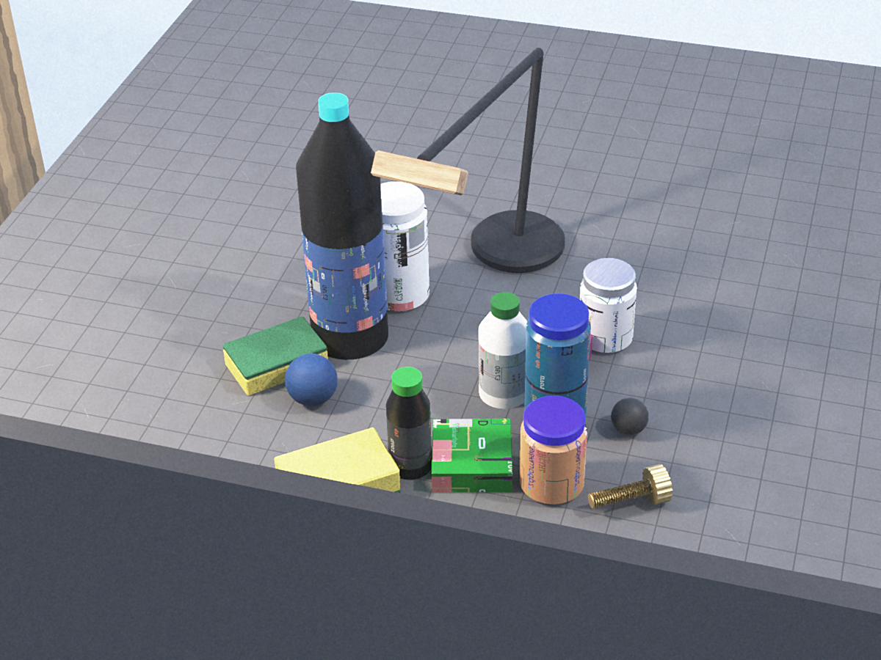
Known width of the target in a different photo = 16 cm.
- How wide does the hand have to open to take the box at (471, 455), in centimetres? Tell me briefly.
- In reality, the box at (471, 455) is 8 cm wide.
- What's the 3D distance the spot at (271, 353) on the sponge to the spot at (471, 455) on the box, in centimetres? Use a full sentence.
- The straight-line distance between the spot at (271, 353) on the sponge and the spot at (471, 455) on the box is 27 cm.
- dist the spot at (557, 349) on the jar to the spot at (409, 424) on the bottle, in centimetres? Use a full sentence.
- The straight-line distance between the spot at (557, 349) on the jar and the spot at (409, 424) on the bottle is 17 cm.
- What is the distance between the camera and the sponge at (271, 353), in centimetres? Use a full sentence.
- The camera is separated from the sponge at (271, 353) by 176 cm.
